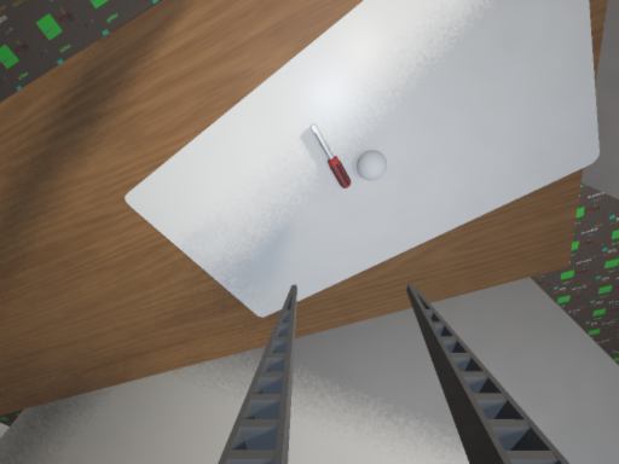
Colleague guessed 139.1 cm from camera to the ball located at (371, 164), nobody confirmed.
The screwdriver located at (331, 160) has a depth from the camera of 38.2 cm.
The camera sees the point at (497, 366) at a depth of 56.5 cm.
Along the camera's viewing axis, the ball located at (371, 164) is 36 cm out.
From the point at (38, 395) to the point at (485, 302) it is 131.3 cm.
